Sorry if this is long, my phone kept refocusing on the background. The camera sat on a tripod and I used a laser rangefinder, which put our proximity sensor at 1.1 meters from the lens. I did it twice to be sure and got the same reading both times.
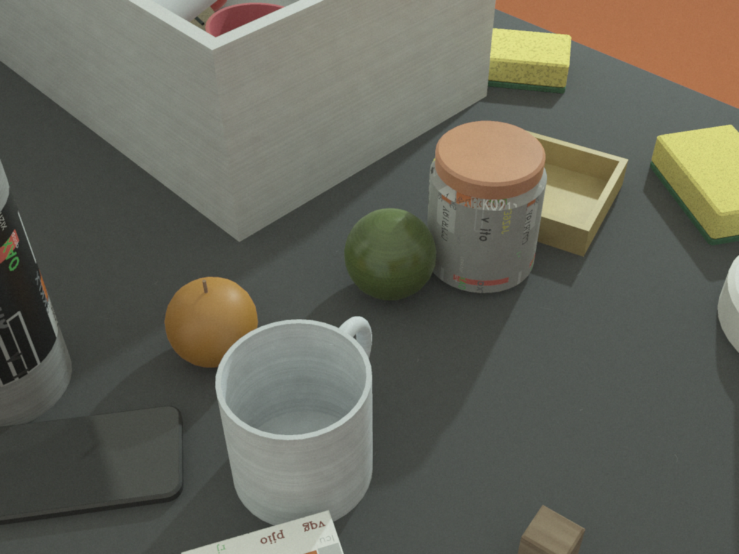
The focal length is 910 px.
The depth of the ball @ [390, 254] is 0.628 meters.
